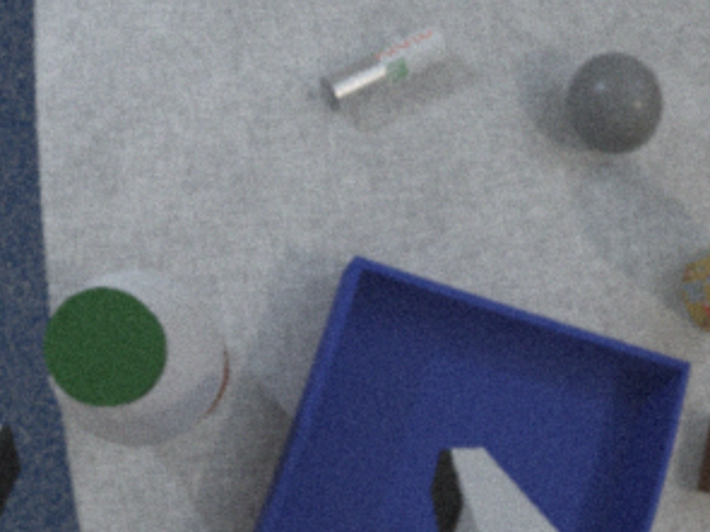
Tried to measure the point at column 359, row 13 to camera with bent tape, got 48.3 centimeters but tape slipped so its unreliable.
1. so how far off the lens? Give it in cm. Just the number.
36.9
